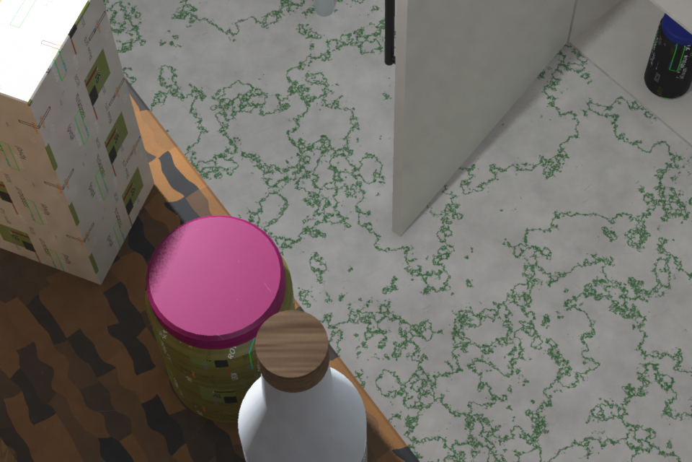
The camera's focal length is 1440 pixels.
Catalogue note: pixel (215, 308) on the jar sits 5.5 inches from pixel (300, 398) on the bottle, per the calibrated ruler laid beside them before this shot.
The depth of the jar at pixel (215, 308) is 30.9 inches.
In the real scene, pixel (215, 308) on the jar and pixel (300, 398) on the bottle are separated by 5.5 inches, point to point.
